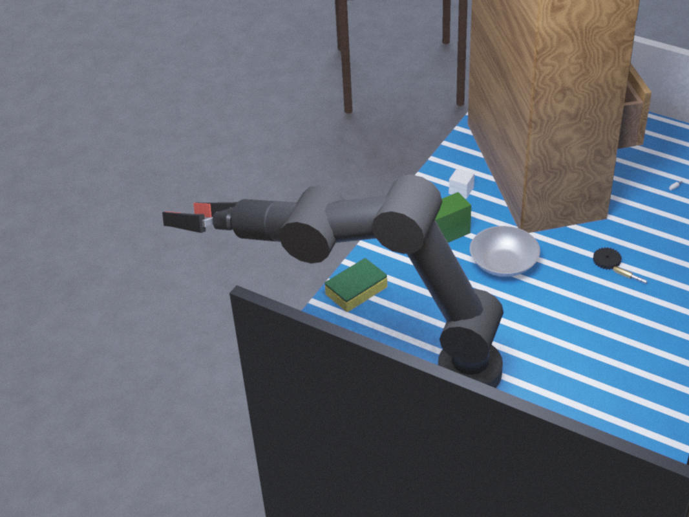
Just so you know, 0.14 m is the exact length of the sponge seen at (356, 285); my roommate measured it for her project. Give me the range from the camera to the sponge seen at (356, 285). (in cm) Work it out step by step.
True span = 14.0 cm (your figure)
Edges: (331, 300), (380, 269)
Span in pixels = sqrt((380 - 331)**2 + (300 - 269)**2) = 58 px
Focal length ~ 1150 px
Depth = focal length * true span / span in pixels = 1150 * 14.0 / 58 = 277.6 cm
